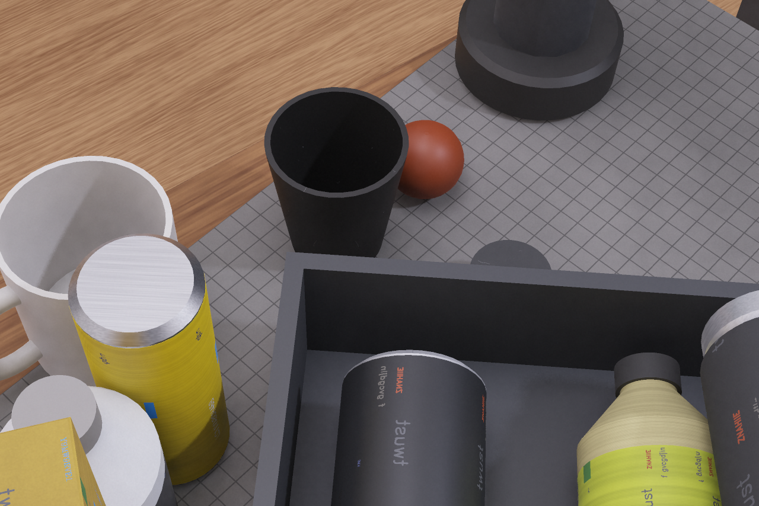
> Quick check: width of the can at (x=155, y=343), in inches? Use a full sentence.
The true width of the can at (x=155, y=343) is 2 inches.
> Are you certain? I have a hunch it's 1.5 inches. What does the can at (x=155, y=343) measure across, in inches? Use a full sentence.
For the can at (x=155, y=343), the width is 2 inches.
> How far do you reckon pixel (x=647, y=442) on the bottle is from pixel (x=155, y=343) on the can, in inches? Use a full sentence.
As the crow flies, pixel (x=647, y=442) on the bottle to pixel (x=155, y=343) on the can is 8.2 inches.
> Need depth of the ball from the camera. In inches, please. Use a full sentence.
Seen from the camera, the ball lies at a depth of 24.8 inches.
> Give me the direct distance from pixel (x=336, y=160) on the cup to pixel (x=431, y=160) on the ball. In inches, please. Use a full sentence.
The Euclidean distance from pixel (x=336, y=160) on the cup to pixel (x=431, y=160) on the ball measures 2 inches.
